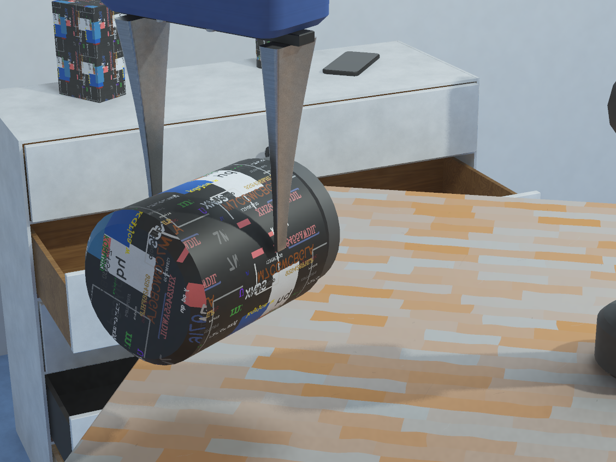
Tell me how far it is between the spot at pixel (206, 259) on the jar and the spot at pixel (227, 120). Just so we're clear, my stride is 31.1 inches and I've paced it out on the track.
Somewhere around 58.1 inches.
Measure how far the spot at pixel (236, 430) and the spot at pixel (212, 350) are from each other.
It comes to 4.4 inches.
